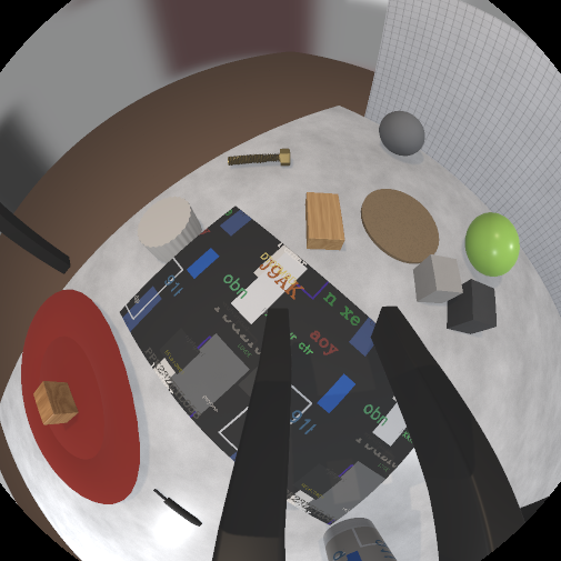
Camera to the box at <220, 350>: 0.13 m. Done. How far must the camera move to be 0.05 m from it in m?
Going by the figure you gave, it's 0.08 m.

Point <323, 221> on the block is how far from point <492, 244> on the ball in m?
Straight line: 0.167 m.

